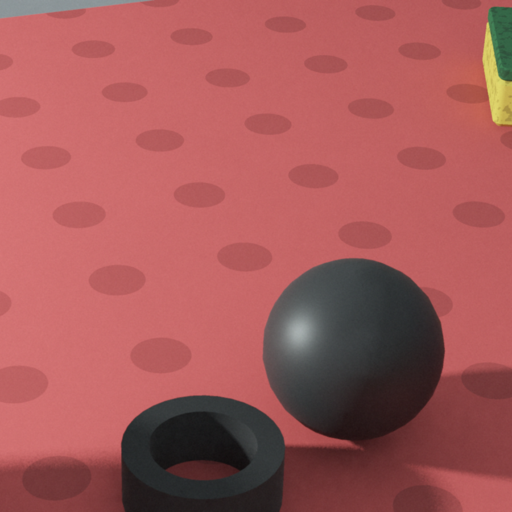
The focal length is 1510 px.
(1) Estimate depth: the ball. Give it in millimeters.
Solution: 442
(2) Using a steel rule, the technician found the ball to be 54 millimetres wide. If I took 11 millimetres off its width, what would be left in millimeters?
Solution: 43
